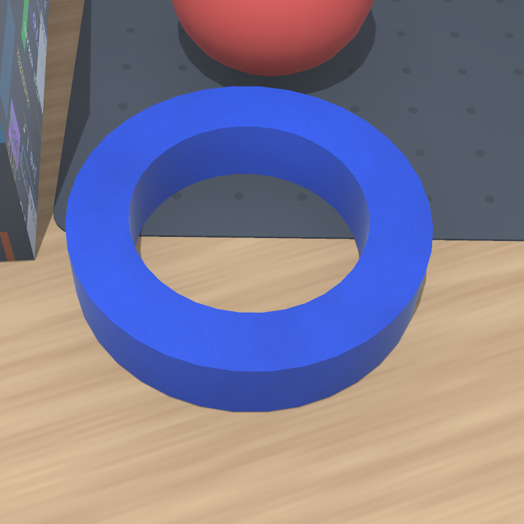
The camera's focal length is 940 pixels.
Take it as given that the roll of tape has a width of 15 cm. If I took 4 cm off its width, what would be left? It works out to 11 cm.
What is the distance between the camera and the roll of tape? 36.2 cm from the camera.
